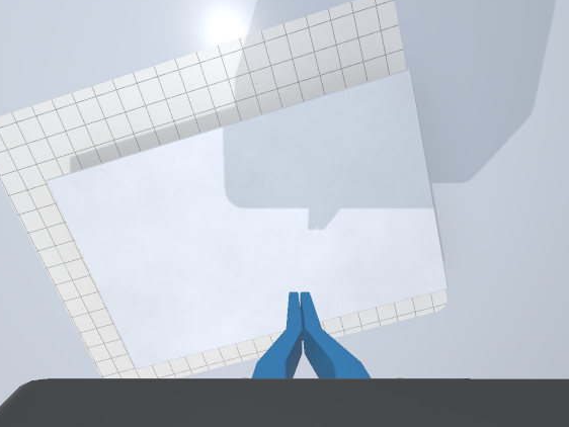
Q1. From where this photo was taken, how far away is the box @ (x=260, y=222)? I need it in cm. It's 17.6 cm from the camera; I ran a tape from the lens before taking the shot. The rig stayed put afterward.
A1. 17.6 centimetres

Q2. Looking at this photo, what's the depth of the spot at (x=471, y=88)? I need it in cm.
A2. 18.2 centimetres

